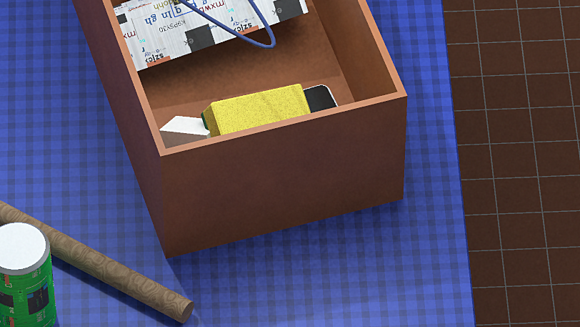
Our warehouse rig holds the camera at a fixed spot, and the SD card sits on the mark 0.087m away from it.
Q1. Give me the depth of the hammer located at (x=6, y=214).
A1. 3.39m

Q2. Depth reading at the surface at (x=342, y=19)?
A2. 3.47m

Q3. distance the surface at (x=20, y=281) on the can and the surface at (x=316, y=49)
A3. 0.5m

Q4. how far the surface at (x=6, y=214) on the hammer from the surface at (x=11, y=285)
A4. 0.17m

